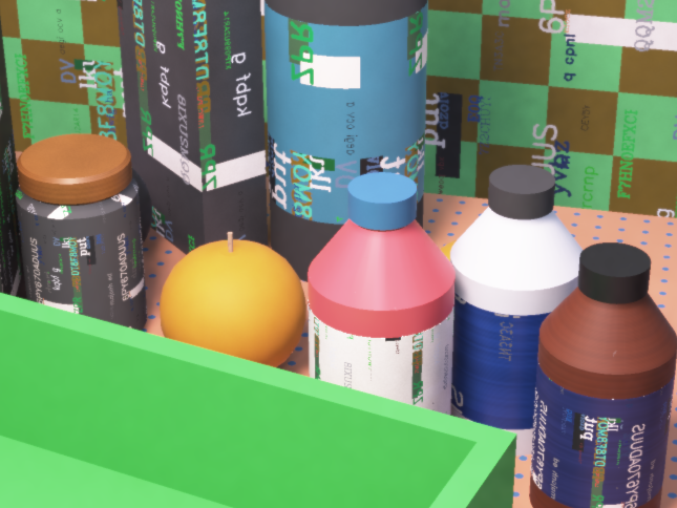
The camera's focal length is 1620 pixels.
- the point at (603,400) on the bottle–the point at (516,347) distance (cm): 7
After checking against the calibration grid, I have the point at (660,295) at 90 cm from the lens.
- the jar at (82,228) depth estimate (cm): 81
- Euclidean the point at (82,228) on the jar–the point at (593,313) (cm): 27
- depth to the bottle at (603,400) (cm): 68
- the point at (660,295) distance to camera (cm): 90
